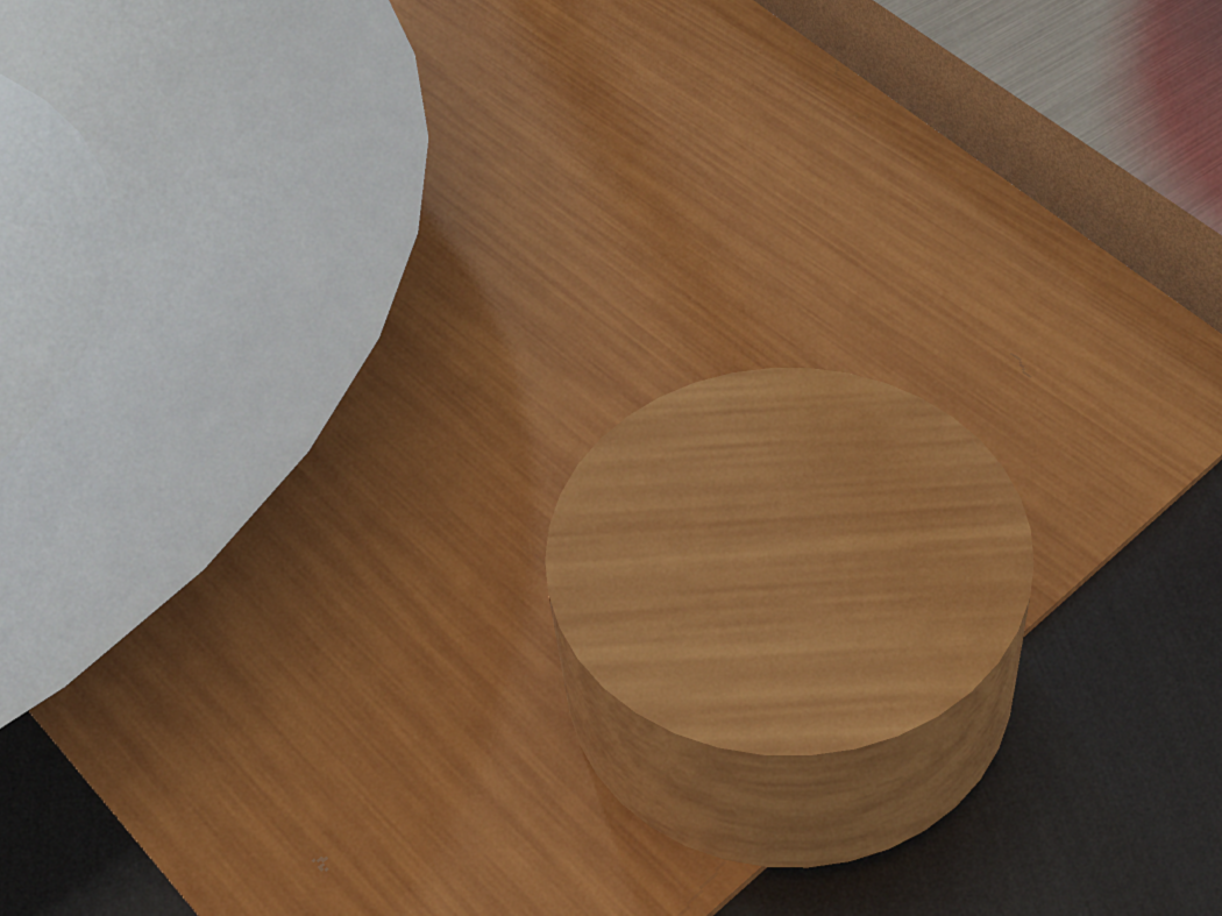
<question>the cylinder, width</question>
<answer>Around 1.8 inches</answer>
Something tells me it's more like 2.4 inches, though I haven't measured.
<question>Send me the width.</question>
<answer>Around 1.8 inches</answer>
